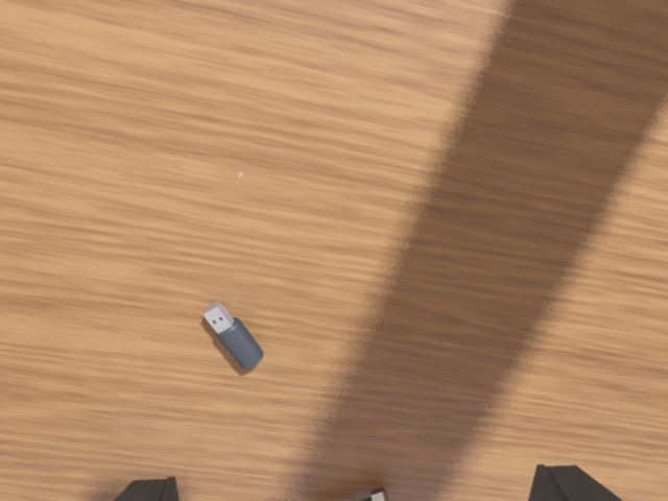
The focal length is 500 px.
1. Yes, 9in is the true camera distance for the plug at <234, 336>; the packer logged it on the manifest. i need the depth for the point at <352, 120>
approximately 7.9in
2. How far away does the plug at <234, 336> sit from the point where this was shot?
9in
